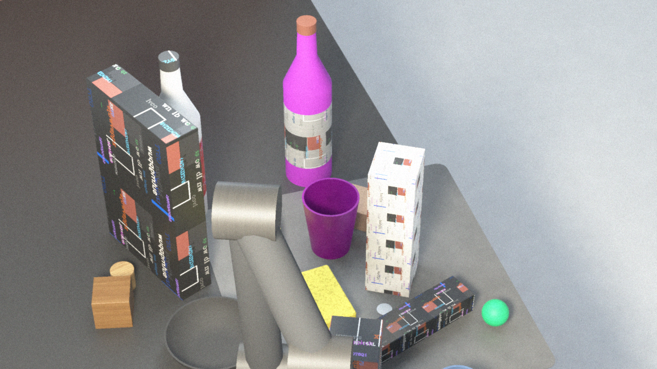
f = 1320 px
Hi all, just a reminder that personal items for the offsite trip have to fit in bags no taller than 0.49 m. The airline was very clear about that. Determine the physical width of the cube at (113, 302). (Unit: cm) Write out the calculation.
Depth ≈ 188.8 cm
Opposite edges: (91, 303), (134, 301)
Apparent size = √((134 - 91)² + (303 - 301)²) = 43 px
Real size = depth × apparent size / focal length = 188.8 × 43 / 1320 = 6.2 cm
